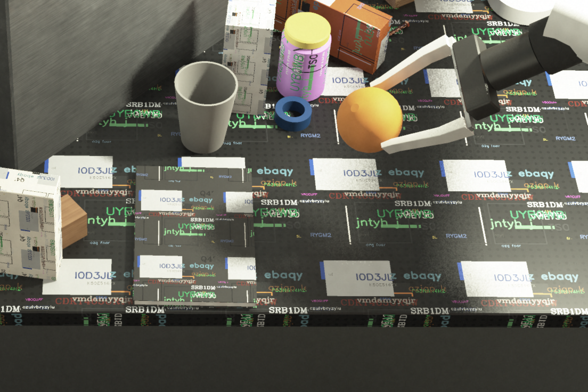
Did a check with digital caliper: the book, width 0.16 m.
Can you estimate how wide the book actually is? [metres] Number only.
0.16
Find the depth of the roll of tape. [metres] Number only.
2.26
